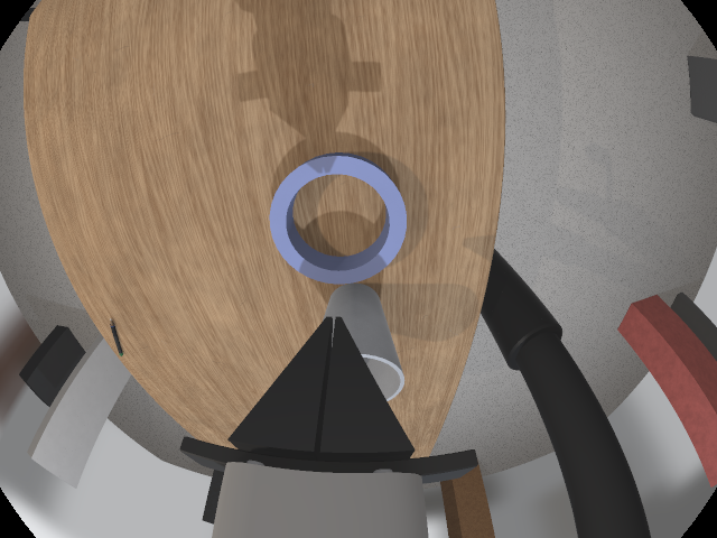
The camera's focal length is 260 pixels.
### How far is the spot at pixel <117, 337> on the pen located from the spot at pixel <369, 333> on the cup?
about 427 millimetres

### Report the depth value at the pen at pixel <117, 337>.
about 289 millimetres

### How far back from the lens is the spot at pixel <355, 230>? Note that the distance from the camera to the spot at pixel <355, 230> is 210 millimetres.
210 millimetres

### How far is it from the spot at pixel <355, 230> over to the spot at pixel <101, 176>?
about 280 millimetres

